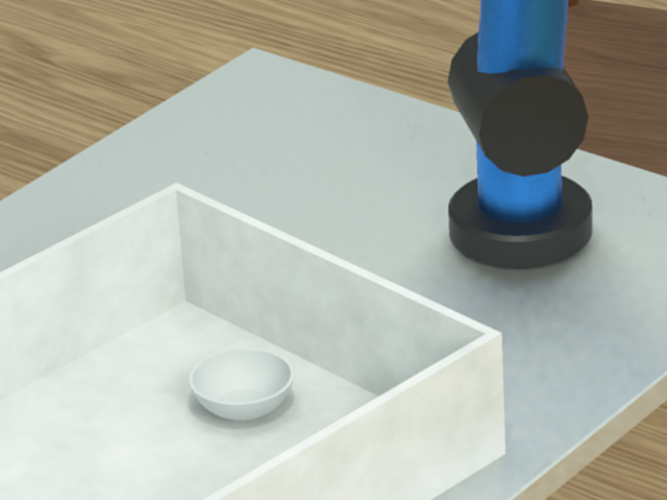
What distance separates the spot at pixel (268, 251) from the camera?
About 3.02 meters.
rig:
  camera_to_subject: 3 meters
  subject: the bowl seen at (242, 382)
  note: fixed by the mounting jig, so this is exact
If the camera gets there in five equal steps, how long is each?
0.6 meters.
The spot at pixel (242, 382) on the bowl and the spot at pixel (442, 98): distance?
About 2.11 meters.
